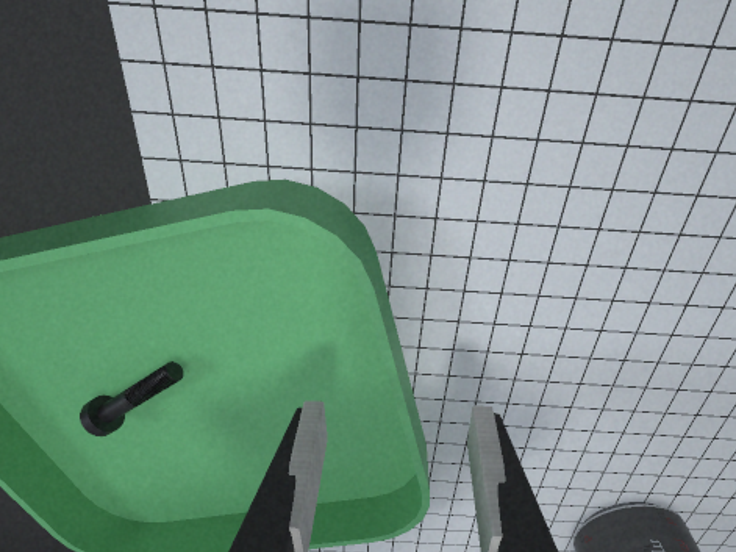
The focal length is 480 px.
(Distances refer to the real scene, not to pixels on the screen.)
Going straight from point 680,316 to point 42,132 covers 21.4 centimeters.
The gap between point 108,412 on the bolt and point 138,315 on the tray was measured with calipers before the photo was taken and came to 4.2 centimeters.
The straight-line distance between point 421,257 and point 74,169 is 11 centimeters.
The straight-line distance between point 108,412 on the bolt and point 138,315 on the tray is 4.2 centimeters.
